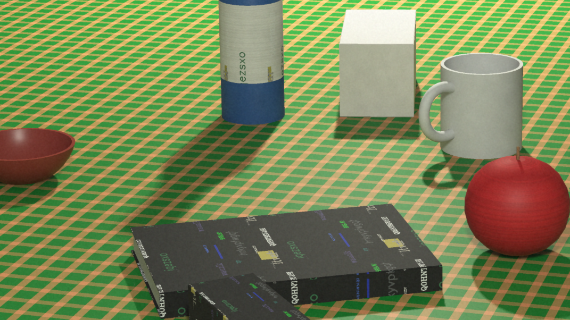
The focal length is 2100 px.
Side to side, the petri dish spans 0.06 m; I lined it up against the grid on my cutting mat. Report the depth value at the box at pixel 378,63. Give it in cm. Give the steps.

Real size: about 7.2 cm
Opposite edges: (339, 63), (415, 63)
Size in pixels = 415 - 339 = 76 px
Distance from the camera = focal length * real size / size in pixels = 2100 * 7.2 / 76 = 198.9 cm
